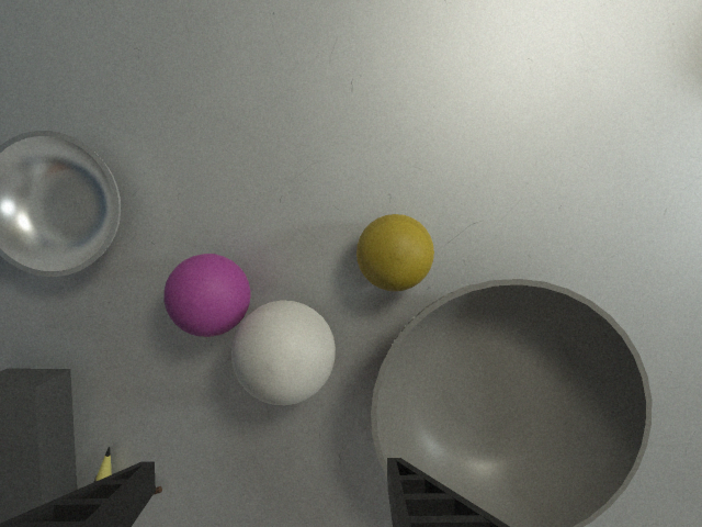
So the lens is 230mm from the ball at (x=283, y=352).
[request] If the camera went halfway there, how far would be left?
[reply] 115mm
